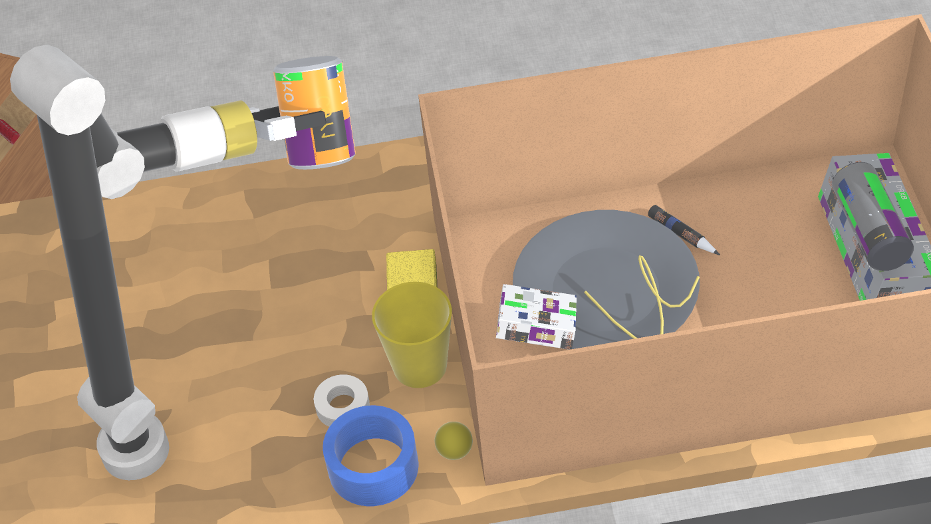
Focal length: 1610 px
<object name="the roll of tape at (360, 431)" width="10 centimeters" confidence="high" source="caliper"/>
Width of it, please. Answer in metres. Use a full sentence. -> The true width of the roll of tape at (360, 431) is 0.1m.
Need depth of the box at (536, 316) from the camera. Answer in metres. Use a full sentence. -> The z-distance from the camera to the box at (536, 316) is 1.86m.
